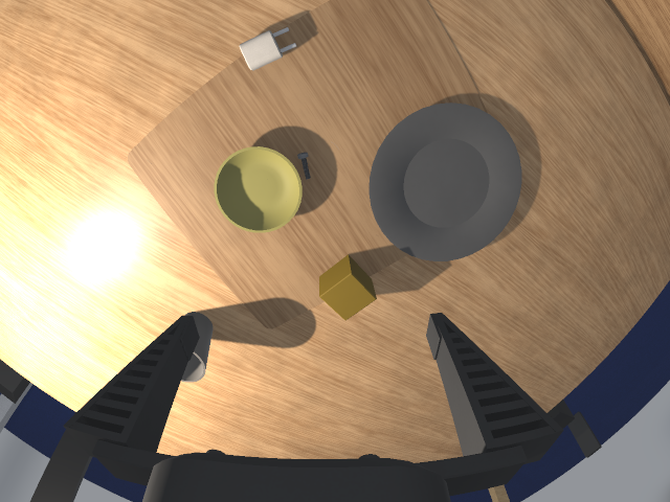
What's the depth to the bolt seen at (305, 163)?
About 14.1 inches.
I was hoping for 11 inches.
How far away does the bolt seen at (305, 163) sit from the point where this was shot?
About 14.1 inches.
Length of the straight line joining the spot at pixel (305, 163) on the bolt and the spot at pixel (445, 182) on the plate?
About 6.4 inches.
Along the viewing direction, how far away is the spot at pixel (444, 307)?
About 18.2 inches.
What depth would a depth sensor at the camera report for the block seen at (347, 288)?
About 15 inches.
